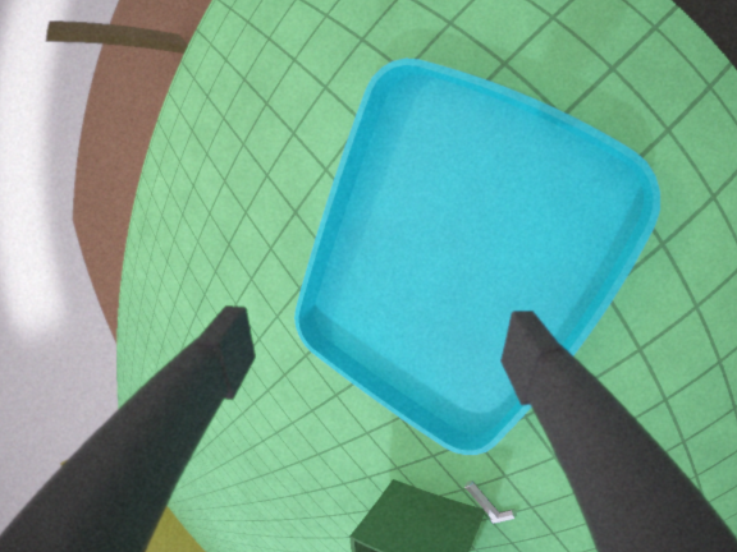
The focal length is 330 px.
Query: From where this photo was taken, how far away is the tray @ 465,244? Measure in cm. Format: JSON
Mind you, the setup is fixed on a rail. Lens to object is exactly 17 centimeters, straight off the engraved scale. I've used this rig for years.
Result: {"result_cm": 17}
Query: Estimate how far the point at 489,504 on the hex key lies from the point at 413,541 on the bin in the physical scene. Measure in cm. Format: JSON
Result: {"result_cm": 6}
